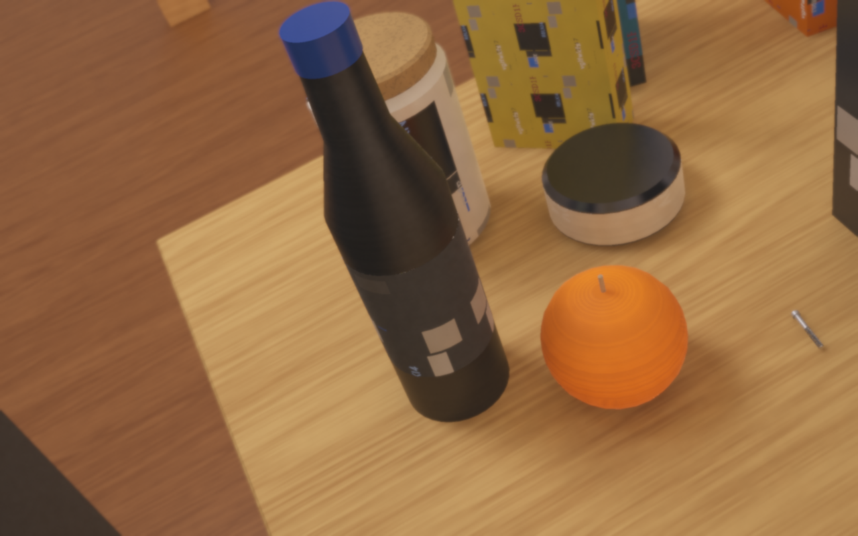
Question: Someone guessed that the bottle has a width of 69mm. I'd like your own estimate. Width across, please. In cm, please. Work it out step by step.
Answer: Depth ≈ 42.4 cm
Endpoints: (333, 238), (447, 185)
Size in pixels = sqrt((447 - 333)^2 + (238 - 185)^2) = 126 px
Focal length ≈ 930 px
Real size = depth * size in pixels / focal length = 42.4 * 126 / 930 = 5.7 cm
